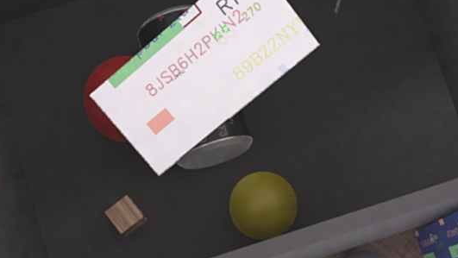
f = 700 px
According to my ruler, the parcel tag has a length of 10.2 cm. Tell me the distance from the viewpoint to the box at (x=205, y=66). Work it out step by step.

Real span ≈ 13.2 cm
Endpoints: (125, 137), (285, 0)
Span in pixels = √((285 - 125)² + (137 - 0)²) = 211 px
Depth = focal length · real span / span in pixels = 700 · 13.2 / 211 = 43.8 cm
